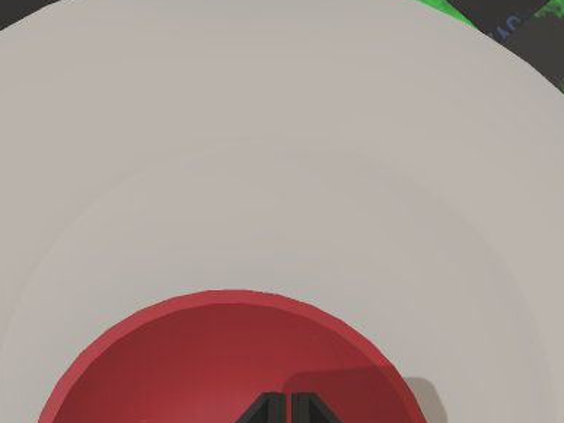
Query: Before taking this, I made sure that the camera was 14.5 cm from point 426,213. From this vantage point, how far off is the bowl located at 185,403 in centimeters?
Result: 11.4 cm
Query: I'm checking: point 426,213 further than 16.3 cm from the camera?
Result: Nope
